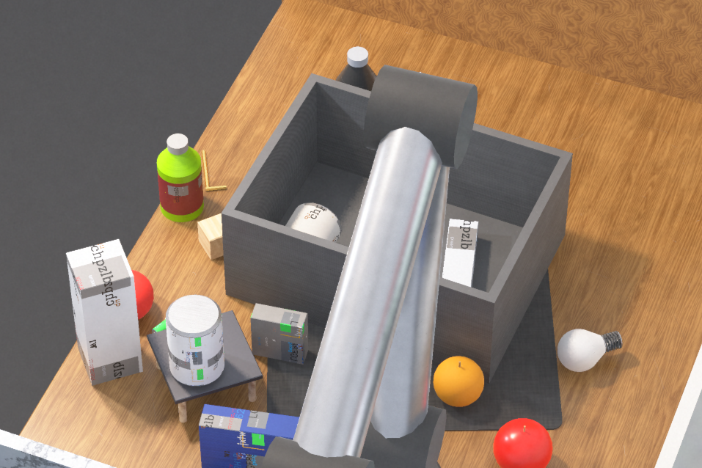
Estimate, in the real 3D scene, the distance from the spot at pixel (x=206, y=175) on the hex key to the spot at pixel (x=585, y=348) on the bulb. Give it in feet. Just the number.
2.1
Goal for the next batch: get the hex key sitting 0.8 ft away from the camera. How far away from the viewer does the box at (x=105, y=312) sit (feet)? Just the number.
10.7
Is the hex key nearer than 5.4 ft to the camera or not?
No
